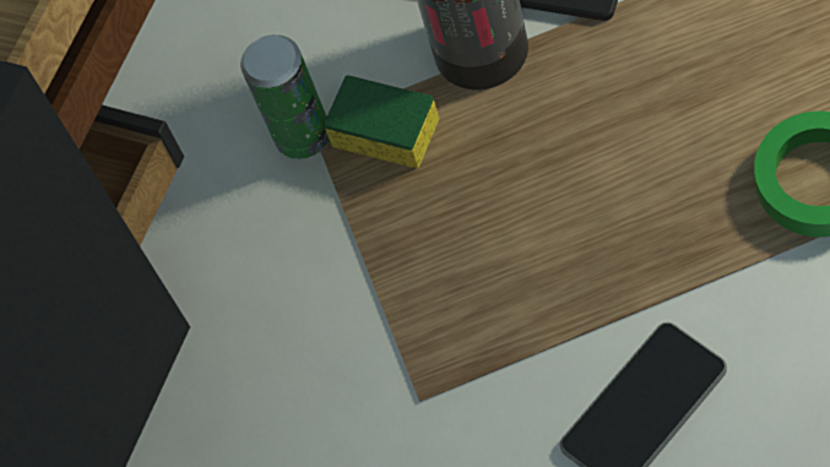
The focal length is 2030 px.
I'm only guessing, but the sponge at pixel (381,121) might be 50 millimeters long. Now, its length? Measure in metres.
0.09 metres
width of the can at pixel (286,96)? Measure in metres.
0.05 metres
